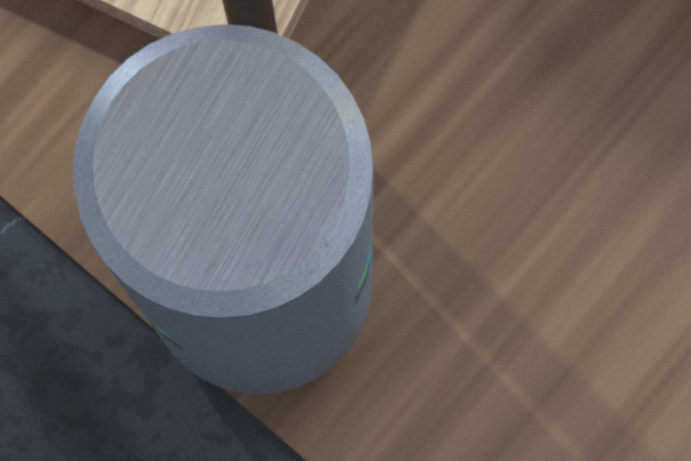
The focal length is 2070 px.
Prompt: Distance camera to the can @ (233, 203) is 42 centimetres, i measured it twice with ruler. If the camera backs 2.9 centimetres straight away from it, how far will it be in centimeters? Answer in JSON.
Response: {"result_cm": 44.9}

